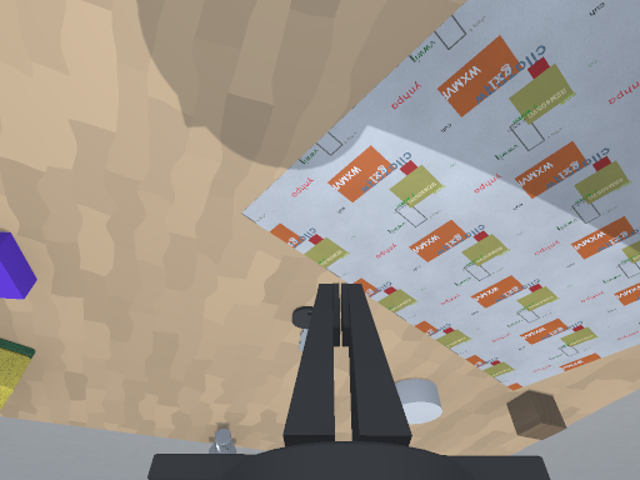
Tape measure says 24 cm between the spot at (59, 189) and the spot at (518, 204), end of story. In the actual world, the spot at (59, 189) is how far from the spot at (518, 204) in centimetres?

24 cm.

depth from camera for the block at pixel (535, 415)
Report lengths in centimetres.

Roughly 34.7 cm.

